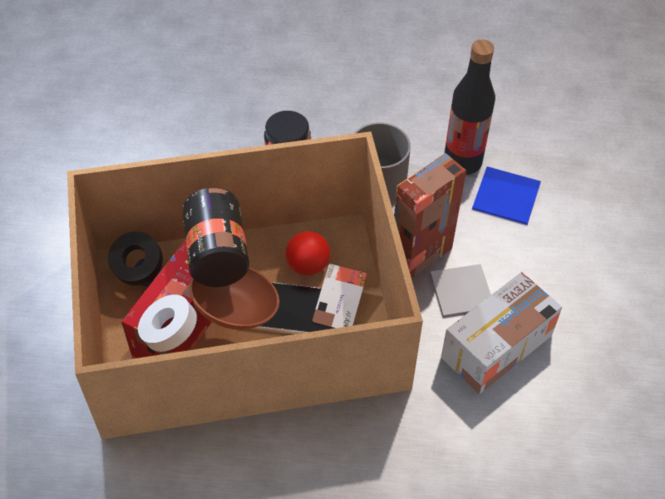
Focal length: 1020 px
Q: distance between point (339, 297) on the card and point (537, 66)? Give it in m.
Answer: About 0.57 m
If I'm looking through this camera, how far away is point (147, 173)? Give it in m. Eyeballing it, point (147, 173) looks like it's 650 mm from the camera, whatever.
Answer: About 1.33 m
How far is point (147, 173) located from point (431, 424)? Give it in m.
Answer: About 0.49 m
